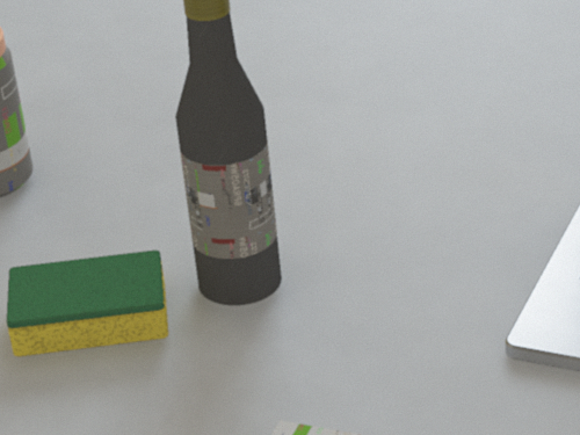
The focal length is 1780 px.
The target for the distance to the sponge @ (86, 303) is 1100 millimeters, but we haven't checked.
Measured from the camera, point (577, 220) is 1298 millimeters away.
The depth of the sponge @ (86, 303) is 1227 millimeters.
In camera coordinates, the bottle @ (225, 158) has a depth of 1199 millimeters.
